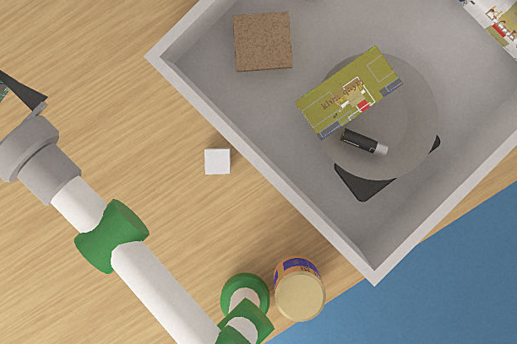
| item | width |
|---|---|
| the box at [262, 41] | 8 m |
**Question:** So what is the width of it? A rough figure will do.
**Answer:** That 8 m doesn't fit this picture. I'd estimate 8 centimeters.

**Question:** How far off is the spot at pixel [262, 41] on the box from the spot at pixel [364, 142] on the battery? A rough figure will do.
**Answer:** 20 centimeters

